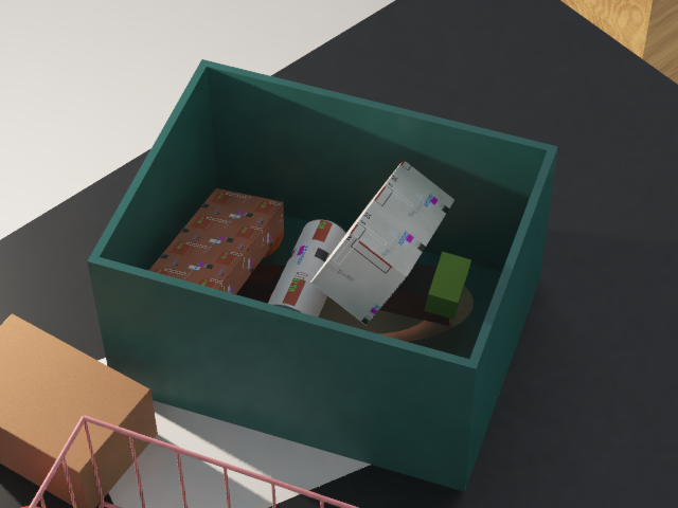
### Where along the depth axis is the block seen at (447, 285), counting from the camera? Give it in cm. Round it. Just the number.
177

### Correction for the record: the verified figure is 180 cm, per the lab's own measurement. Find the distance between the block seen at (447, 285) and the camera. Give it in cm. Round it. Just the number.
180

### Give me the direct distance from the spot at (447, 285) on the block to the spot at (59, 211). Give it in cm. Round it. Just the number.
54

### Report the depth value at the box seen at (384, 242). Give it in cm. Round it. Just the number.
173

